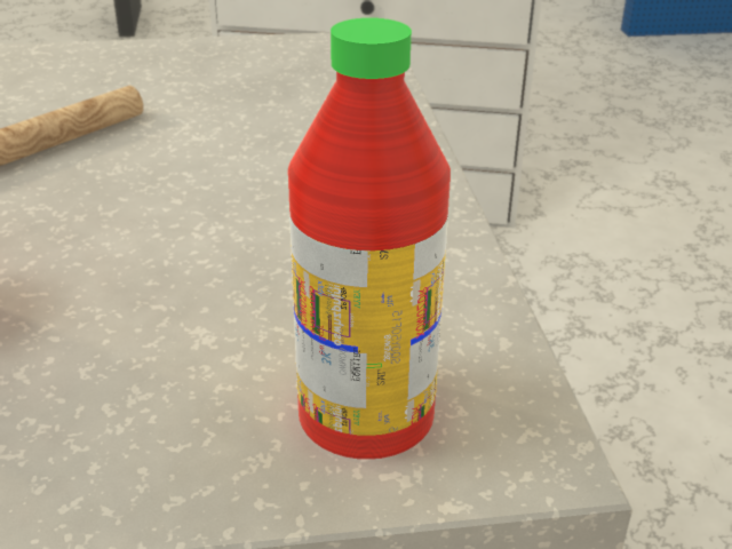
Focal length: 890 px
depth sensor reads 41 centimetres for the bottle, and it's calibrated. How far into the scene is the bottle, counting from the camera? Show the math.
Depth = 41.0 cm, as given
There's nothing to calculate: the depth is 41.0 cm.
